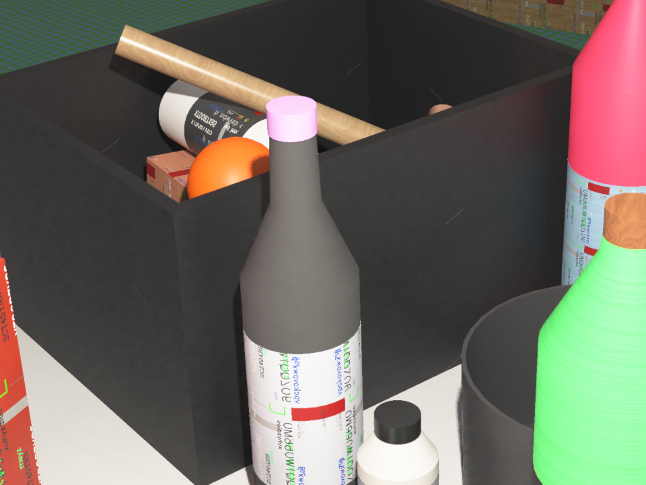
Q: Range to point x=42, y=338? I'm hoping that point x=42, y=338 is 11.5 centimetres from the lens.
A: 116.2 centimetres
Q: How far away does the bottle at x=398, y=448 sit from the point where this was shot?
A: 88 centimetres
